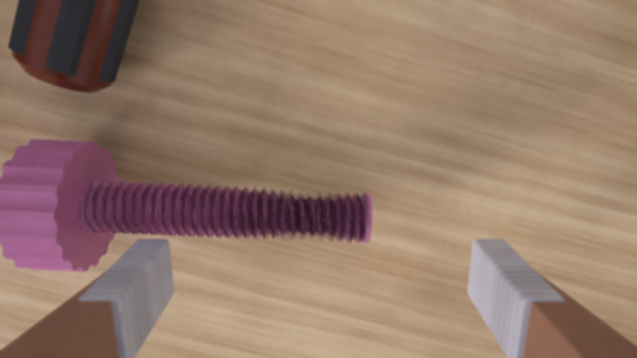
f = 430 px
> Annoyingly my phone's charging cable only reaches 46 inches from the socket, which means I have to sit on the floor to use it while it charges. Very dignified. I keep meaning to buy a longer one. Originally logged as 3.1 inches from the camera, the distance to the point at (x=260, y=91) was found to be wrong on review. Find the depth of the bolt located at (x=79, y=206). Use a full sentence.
Seen from the camera, the bolt located at (x=79, y=206) lies at a depth of 4.8 inches.
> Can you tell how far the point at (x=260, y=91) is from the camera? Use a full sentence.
Along the camera's viewing axis, the point at (x=260, y=91) is 5.4 inches out.
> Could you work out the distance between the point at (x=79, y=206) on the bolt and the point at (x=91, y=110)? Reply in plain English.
Straight-line distance, the point at (x=79, y=206) on the bolt to the point at (x=91, y=110): 1.4 inches.
